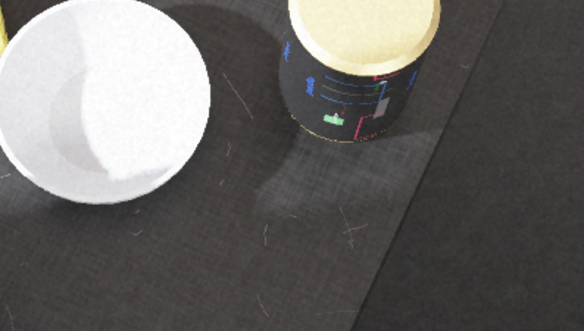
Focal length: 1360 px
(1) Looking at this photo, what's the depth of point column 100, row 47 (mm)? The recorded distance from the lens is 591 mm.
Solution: 591 millimetres.
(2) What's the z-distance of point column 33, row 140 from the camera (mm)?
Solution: 575 millimetres.
